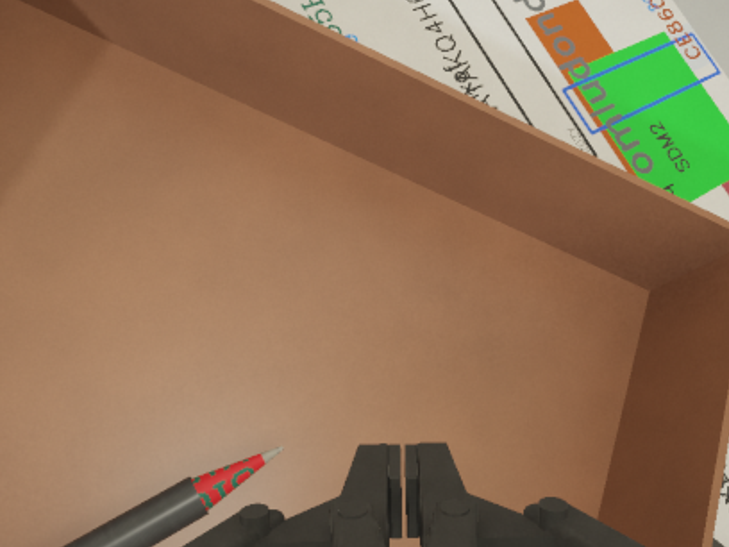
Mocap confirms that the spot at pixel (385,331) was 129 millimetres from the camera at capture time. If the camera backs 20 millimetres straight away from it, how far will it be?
149 millimetres
